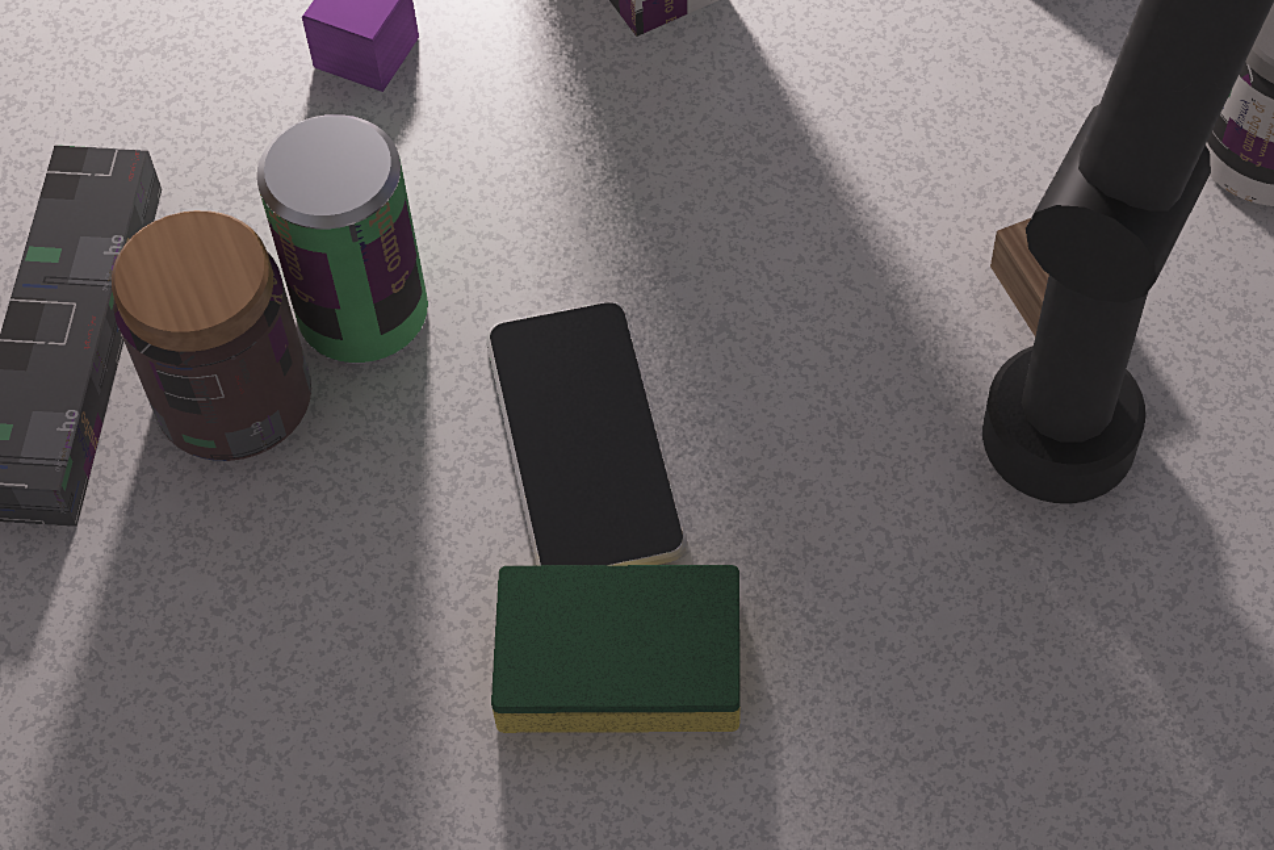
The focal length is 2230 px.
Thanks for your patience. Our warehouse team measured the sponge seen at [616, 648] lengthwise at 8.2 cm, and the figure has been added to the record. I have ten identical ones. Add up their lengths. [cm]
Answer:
82
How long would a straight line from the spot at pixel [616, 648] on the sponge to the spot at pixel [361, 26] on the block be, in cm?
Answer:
28.5
